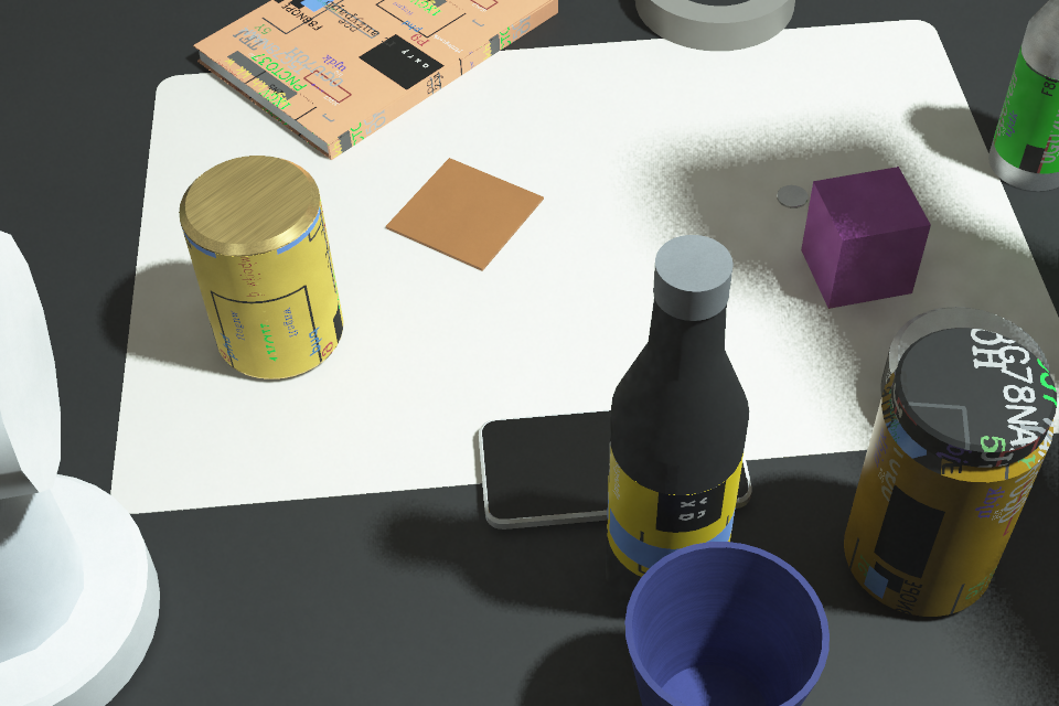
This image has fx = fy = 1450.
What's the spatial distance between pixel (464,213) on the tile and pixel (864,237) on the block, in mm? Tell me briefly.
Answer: Just about 247 mm.
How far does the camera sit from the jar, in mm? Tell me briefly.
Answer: About 623 mm.
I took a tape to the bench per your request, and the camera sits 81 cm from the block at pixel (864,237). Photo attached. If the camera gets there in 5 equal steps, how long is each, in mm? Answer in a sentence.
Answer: That comes to 162 mm.
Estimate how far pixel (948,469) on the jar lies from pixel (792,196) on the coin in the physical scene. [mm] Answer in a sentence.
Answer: I get 319 mm.
